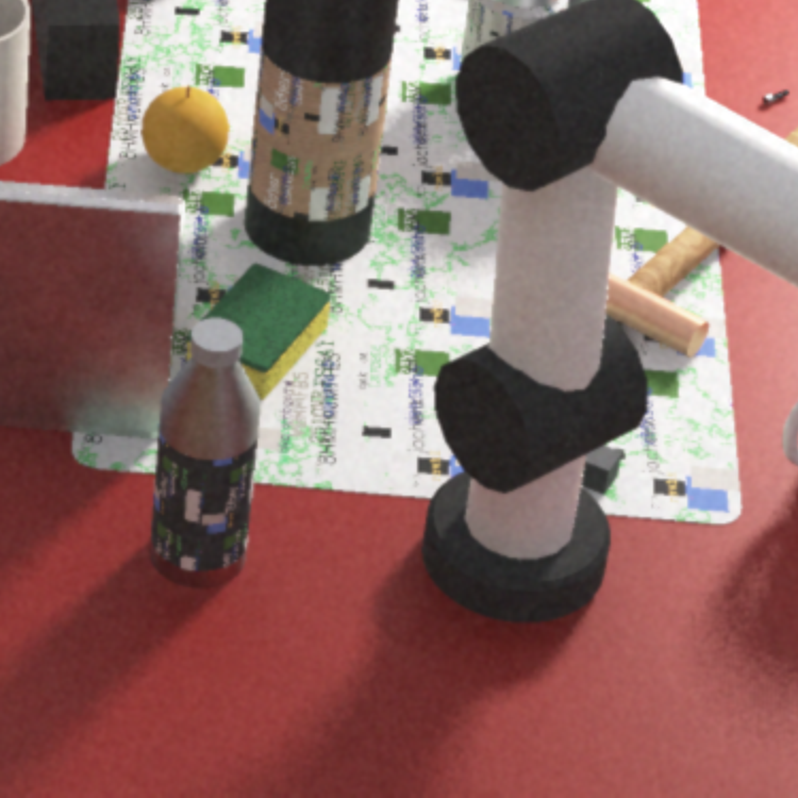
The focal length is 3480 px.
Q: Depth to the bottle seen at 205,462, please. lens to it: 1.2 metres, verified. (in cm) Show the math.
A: Distance from the camera ~ 120.0 cm, as given
So the depth is 120.0 cm.
